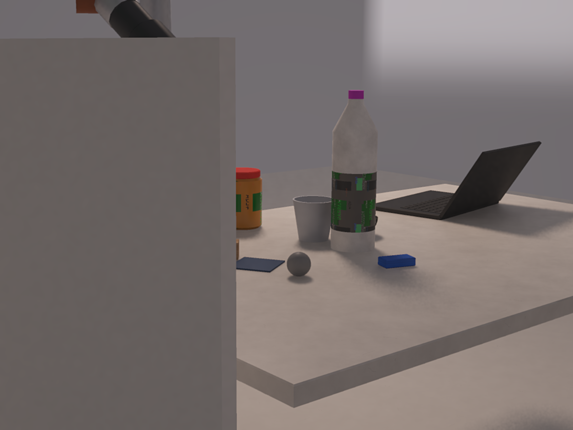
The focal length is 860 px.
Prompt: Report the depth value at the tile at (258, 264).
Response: ~156 cm

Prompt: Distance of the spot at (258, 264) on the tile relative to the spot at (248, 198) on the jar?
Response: ~32 cm

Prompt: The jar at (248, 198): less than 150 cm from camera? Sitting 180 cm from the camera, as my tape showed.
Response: No

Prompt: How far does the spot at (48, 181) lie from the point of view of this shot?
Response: ~117 cm

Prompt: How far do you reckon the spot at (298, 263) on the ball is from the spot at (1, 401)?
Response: ~54 cm

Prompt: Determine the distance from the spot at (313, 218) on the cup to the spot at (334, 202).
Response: ~8 cm

